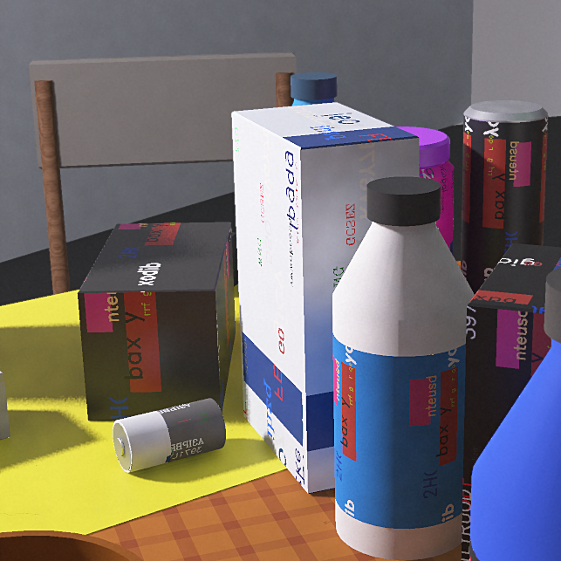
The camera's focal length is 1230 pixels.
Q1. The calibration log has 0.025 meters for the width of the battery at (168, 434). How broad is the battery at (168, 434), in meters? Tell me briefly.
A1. The battery at (168, 434) measures 0.025 meters across.

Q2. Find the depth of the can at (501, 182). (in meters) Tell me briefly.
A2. Seen from the camera, the can at (501, 182) lies at a depth of 0.75 meters.

